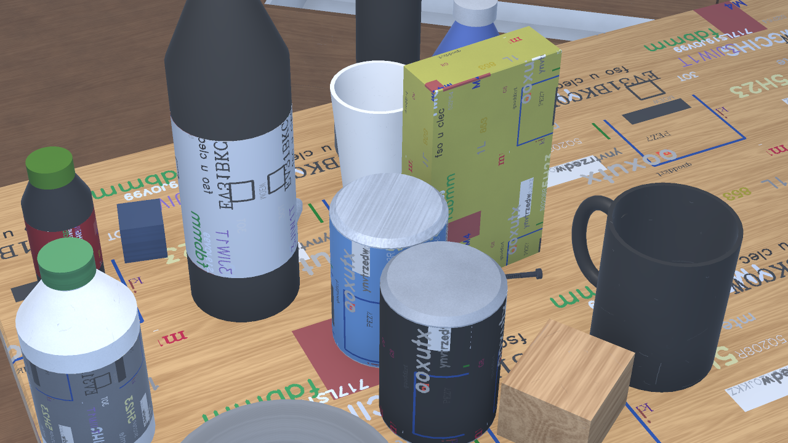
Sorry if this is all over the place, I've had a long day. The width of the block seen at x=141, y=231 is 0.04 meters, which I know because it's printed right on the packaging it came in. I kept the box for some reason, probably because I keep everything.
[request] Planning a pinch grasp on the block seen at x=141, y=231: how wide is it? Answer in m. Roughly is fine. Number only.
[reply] 0.04
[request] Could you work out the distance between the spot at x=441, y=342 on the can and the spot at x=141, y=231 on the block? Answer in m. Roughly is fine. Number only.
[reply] 0.36
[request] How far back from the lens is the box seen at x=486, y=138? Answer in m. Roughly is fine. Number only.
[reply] 1.09
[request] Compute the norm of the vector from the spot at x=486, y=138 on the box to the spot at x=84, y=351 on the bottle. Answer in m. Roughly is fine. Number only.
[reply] 0.38
